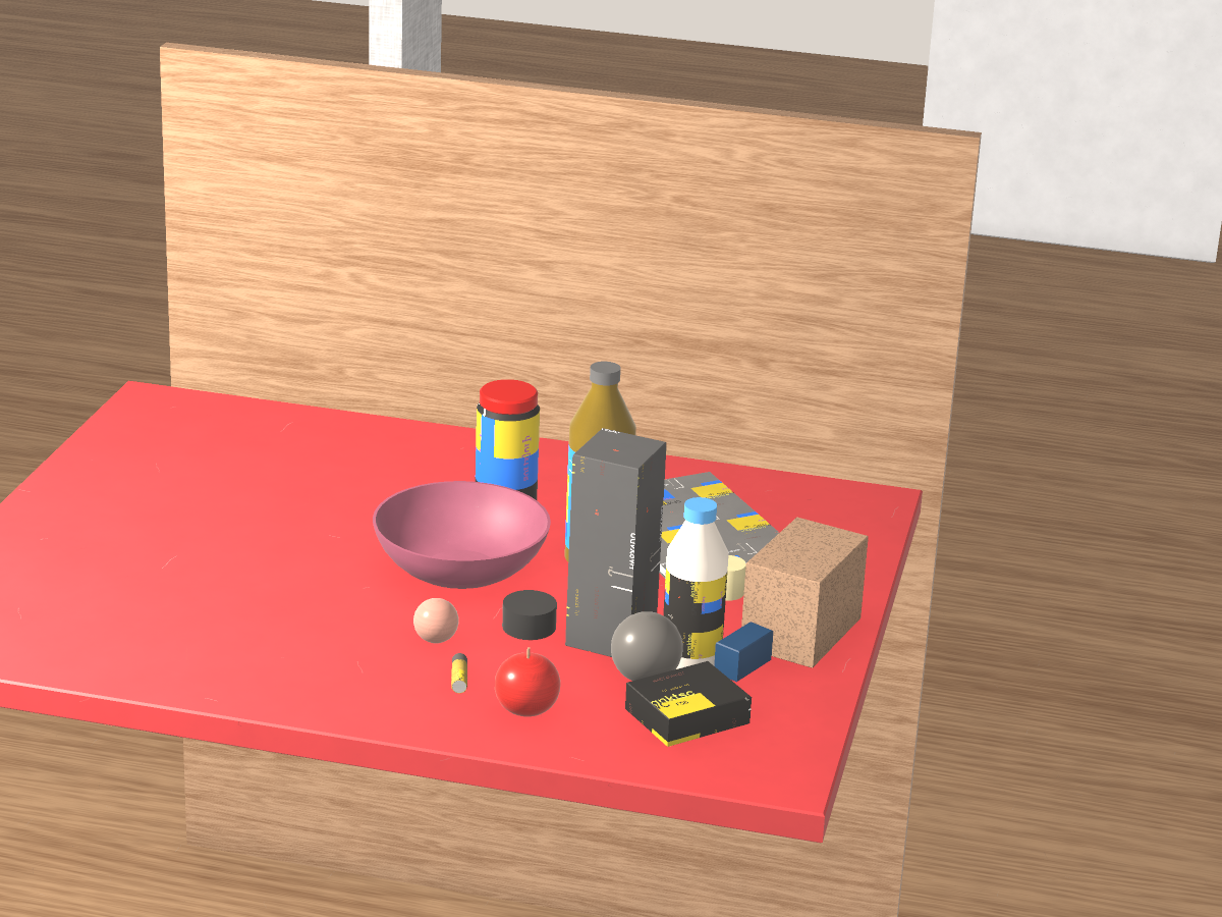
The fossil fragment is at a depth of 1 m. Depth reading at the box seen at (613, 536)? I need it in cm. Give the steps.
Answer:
Physical size ~ 21.3 cm
Edge pixels: (608, 655), (620, 432)
Size in the image = sqrt((620 - 608)**2 + (655 - 432)**2) = 223 px
Focal length ~ 2590 px
Depth = focal length * physical size / size in the image = 2590 * 21.3 / 223 = 247.4 cm
